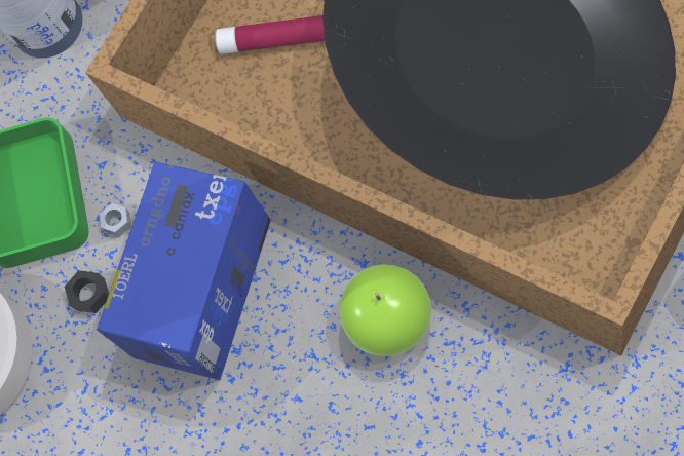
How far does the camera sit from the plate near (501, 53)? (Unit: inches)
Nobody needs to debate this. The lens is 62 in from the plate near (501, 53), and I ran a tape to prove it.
62 in
